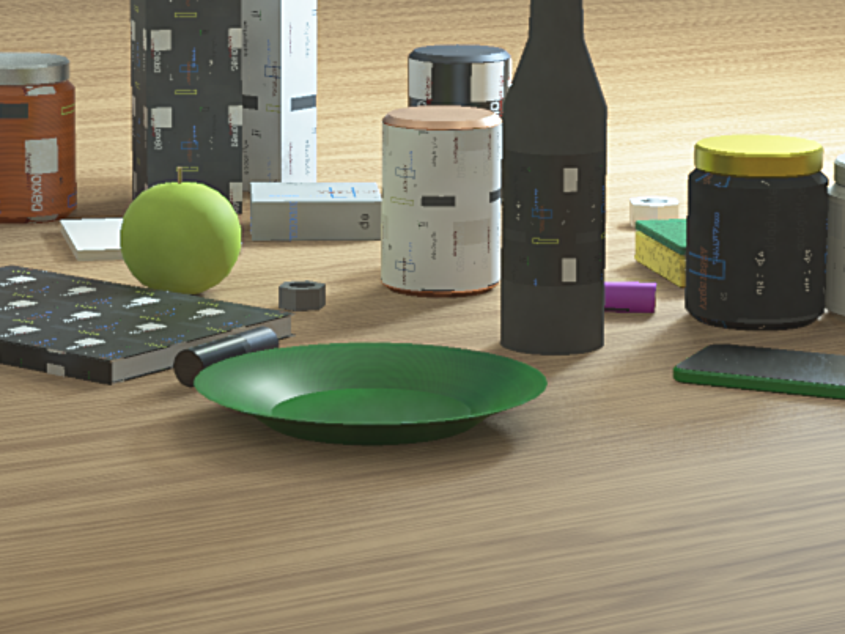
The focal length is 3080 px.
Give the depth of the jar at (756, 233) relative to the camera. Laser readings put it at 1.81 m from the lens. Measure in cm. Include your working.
Depth ≈ 181.0 cm (given)
There's nothing to calculate: the depth is 181.0 cm.
